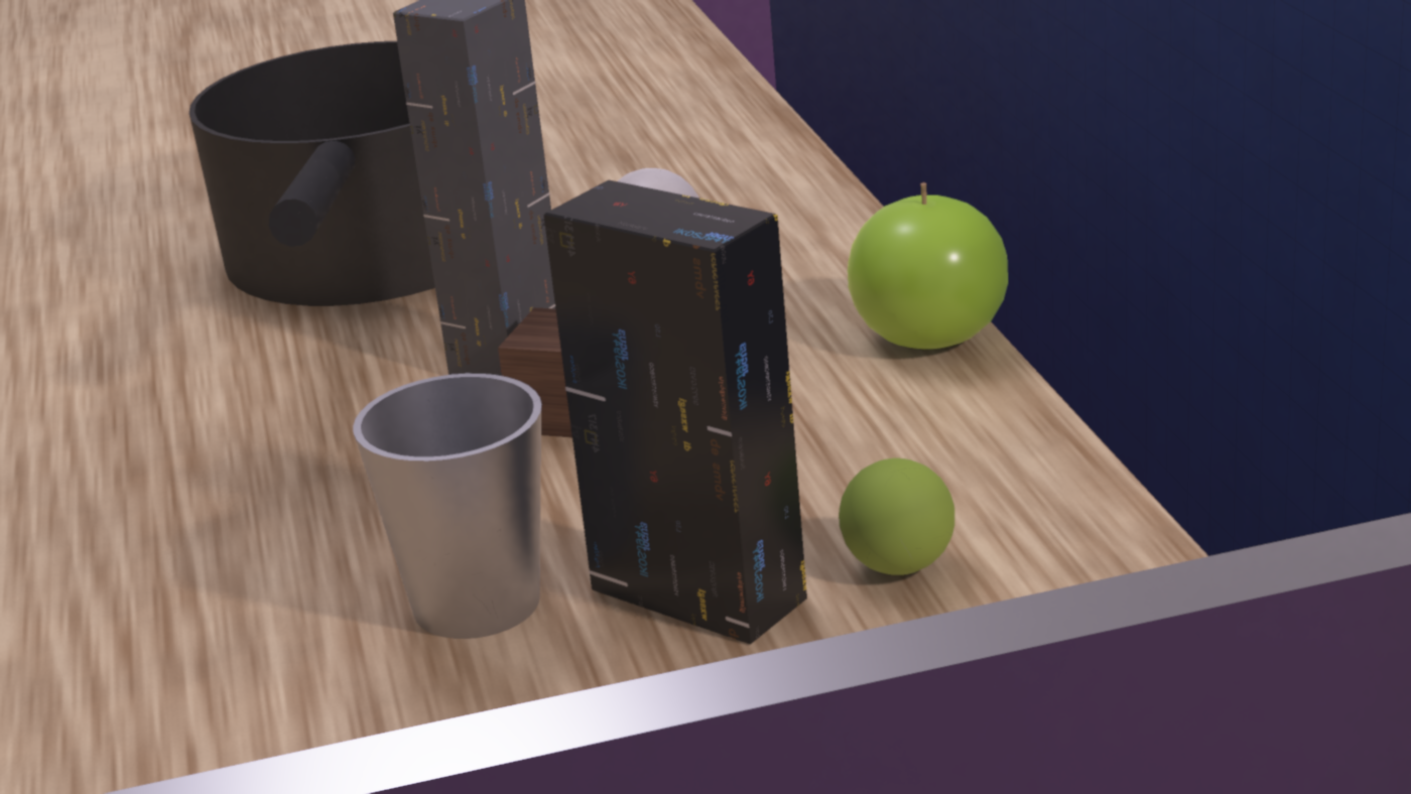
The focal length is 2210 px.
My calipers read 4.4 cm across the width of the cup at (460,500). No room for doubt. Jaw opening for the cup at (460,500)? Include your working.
Real span = 4.4 cm (as stated)
There's nothing to calculate: the width is 4.4 cm.
